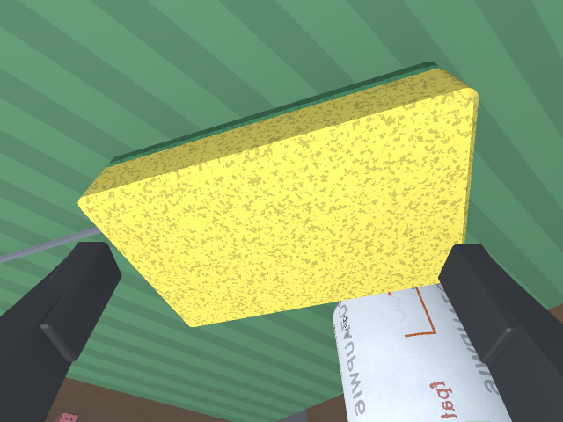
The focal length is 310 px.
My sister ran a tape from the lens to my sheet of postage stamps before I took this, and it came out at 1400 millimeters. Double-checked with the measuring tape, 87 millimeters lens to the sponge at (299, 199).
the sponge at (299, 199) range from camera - 87 millimeters.
